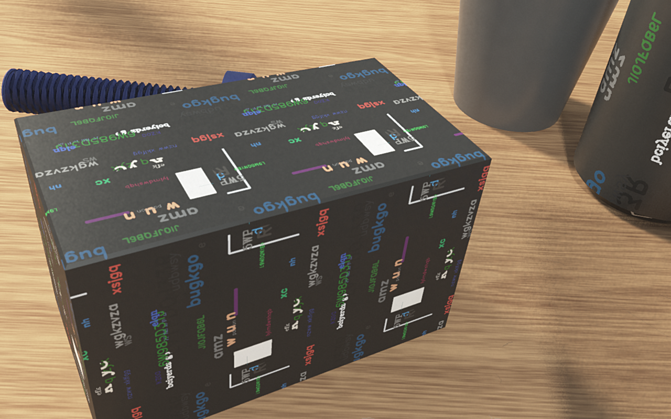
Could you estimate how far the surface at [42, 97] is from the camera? Around 302 millimeters.
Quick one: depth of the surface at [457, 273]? Somewhere near 230 millimeters.
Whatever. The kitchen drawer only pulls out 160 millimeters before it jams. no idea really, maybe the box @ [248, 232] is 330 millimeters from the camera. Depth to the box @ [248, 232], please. It's roughly 172 millimeters from the lens.
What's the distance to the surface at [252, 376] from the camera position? Depth: 209 millimeters.
